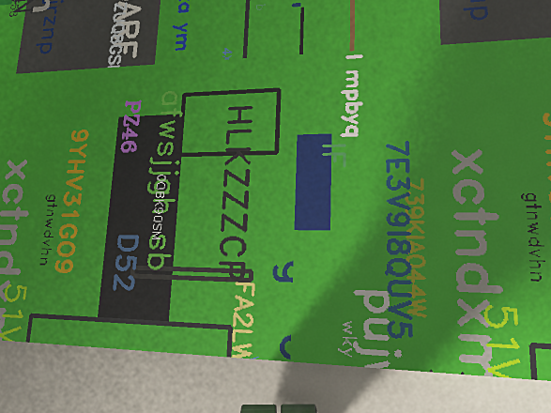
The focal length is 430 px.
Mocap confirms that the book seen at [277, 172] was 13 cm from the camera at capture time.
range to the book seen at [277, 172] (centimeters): 13
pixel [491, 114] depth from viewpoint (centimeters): 12
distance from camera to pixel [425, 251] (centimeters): 12
